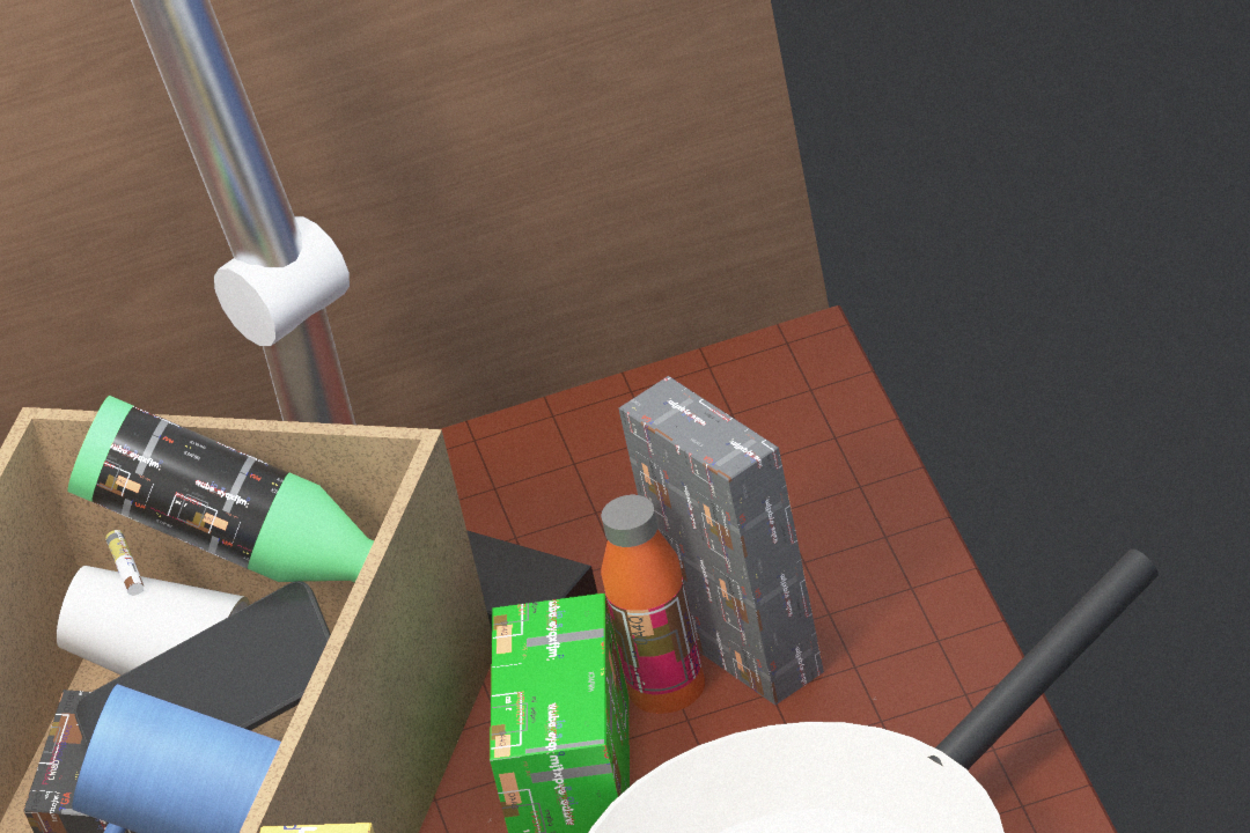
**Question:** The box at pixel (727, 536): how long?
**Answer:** It measures roughly 0.18 m.

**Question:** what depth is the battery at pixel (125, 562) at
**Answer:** 3.27 m, roughly.

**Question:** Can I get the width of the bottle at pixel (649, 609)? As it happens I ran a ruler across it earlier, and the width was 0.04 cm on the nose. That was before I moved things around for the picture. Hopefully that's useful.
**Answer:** 0.04 cm can't be right. It looks like about 0.04 m.

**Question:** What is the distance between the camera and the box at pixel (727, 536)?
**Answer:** Roughly 3.19 m.

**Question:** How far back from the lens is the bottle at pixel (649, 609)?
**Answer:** The camera is 3.22 m from the bottle at pixel (649, 609).

